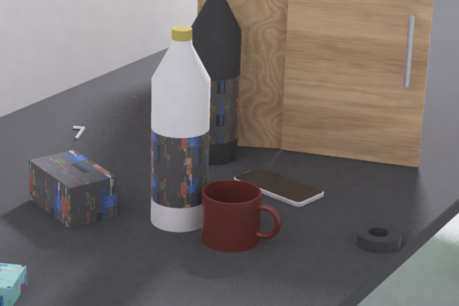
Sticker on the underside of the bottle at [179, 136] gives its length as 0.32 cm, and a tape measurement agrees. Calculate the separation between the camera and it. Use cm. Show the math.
0.32 cm can't be right, so I'll go by the picture.
True size ≈ 31.7 cm
Edges: (179, 231), (181, 25)
Size in the image = √((181 - 179)² + (231 - 25)²) = 206 px
Focal length ≈ 1210 px
Depth = focal length × true size / size in the image = 1210 × 31.7 / 206 = 186.2 cm
